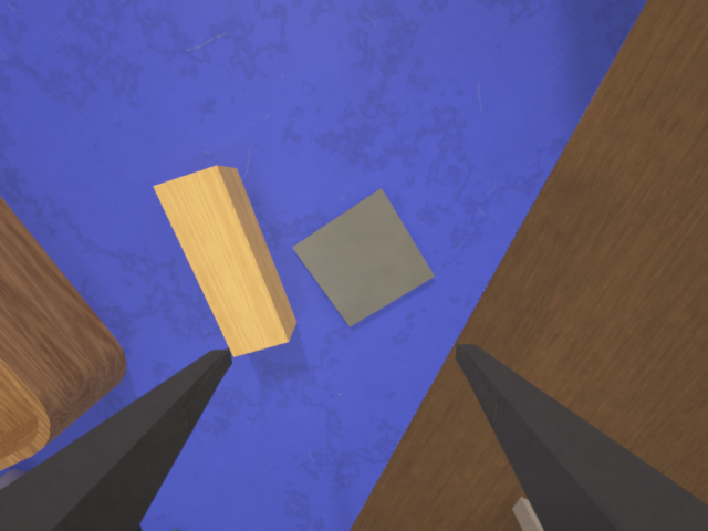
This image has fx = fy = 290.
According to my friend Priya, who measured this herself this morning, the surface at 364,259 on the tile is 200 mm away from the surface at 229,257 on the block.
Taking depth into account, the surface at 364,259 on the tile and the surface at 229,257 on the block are 200 mm apart.
